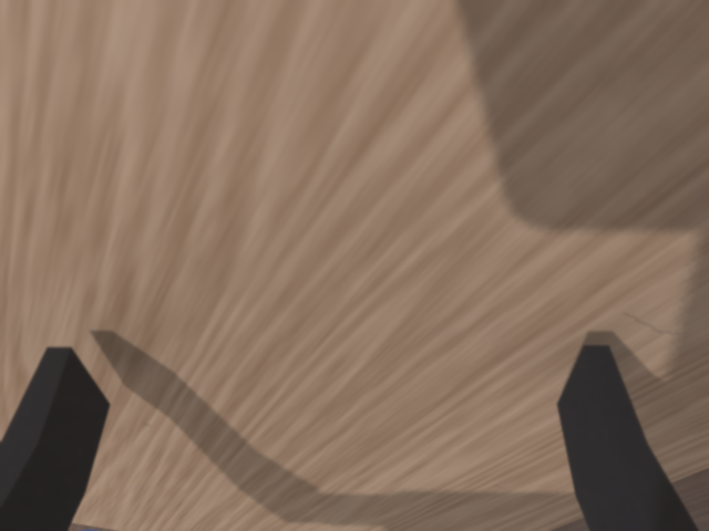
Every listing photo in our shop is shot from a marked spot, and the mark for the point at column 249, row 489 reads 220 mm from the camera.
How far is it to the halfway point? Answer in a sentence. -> That would be 110 mm.
